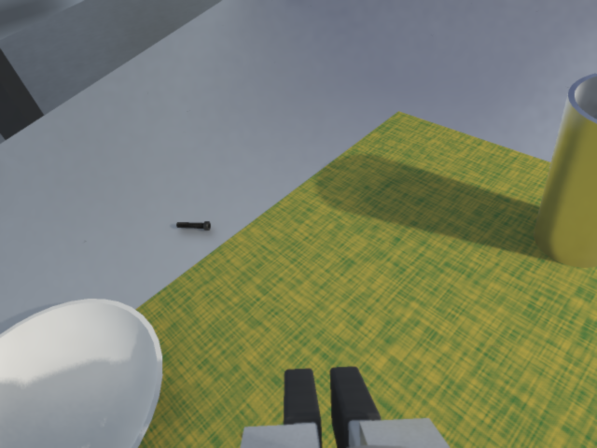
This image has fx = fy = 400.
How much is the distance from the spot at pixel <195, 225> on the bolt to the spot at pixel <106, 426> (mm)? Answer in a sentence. The vector from the spot at pixel <195, 225> on the bolt to the spot at pixel <106, 426> has a length of 154 millimetres.
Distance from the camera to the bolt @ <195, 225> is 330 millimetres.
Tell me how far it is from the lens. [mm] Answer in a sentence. The camera is separated from the bolt @ <195, 225> by 330 millimetres.
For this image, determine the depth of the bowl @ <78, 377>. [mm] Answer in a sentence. Measured from the camera, the bowl @ <78, 377> is 249 millimetres away.
